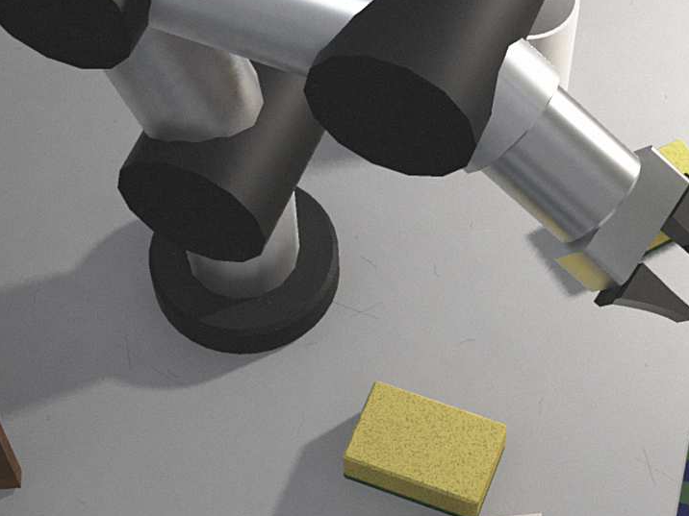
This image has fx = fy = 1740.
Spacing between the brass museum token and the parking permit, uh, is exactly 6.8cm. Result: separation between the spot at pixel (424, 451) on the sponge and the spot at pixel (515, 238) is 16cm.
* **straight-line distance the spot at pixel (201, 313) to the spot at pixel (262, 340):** 4cm
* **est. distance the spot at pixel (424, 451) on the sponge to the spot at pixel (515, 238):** 16cm
